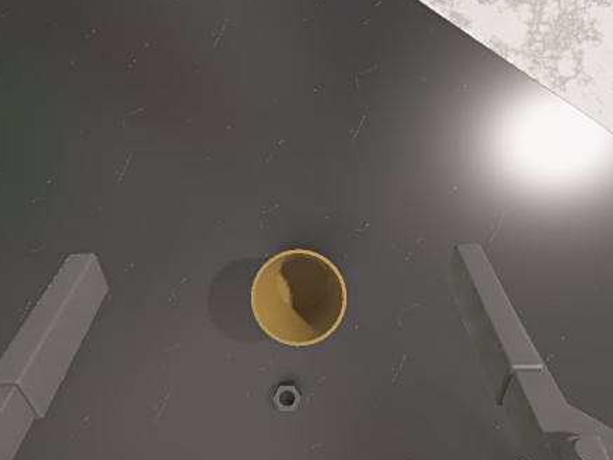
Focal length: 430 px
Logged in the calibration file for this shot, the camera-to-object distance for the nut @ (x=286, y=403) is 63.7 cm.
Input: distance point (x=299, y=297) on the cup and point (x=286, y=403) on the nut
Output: about 15 cm
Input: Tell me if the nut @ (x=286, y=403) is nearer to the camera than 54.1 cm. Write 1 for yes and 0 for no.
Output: 0
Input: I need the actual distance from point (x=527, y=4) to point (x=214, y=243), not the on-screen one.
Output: about 157.8 cm
